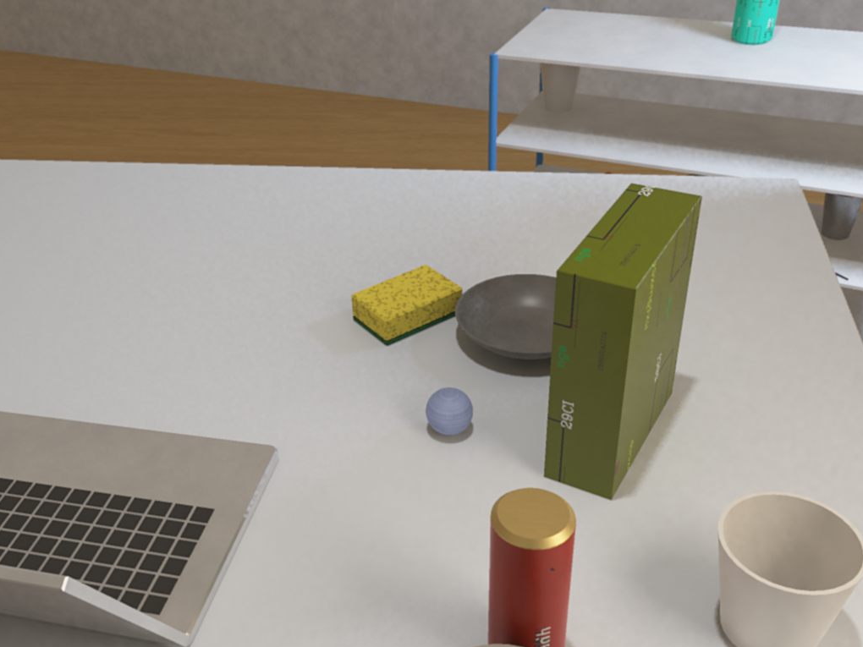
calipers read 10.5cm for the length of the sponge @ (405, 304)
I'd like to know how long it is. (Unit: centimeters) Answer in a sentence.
The span of the sponge @ (405, 304) along its longest direction is 10.5cm.

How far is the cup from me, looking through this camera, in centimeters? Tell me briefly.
The scene depth at the cup is 63.7cm.

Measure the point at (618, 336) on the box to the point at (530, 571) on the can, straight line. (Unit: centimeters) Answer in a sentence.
The point at (618, 336) on the box and the point at (530, 571) on the can are 18.8cm apart.

